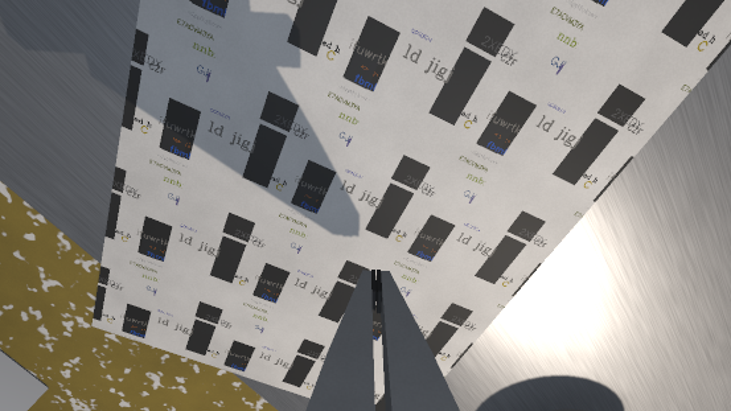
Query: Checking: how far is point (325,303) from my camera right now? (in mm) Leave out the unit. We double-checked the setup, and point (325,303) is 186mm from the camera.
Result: 186
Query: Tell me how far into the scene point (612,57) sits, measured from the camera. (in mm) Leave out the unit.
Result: 125
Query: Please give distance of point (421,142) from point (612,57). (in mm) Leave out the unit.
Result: 80
